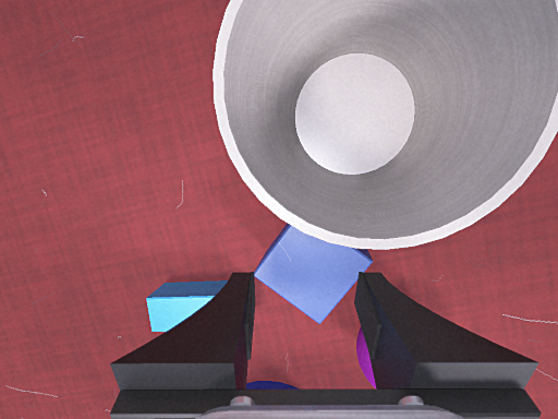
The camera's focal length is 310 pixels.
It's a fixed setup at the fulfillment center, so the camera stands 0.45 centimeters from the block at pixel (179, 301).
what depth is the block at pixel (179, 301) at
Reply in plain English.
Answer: Roughly 16.4 centimeters. The 0.45 centimeters figure must have the wrong number or unit.
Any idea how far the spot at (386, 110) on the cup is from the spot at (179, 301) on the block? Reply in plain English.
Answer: Roughly 14.1 centimeters.
